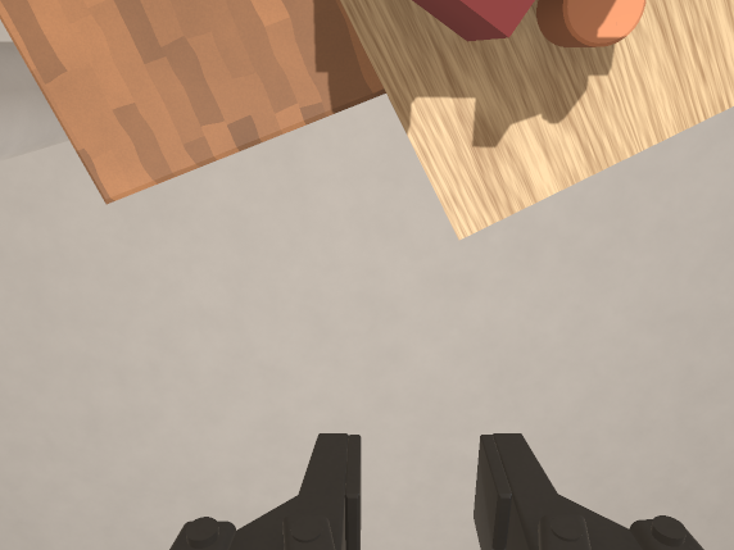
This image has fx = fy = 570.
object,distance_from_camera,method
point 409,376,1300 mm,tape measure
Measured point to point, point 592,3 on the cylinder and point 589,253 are 1036 mm apart.
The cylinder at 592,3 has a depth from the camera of 225 mm.
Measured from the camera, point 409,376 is 1300 mm away.
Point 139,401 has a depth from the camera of 1331 mm.
